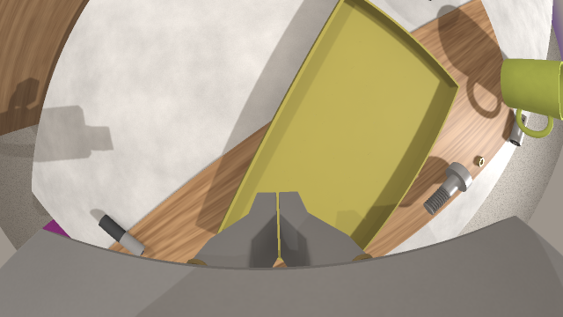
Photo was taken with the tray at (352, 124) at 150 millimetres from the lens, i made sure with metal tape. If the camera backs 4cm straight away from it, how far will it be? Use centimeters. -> 19
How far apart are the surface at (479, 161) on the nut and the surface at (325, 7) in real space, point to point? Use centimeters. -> 22.9
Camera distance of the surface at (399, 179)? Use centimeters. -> 16.7
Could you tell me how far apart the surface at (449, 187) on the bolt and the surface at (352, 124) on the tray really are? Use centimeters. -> 11.8
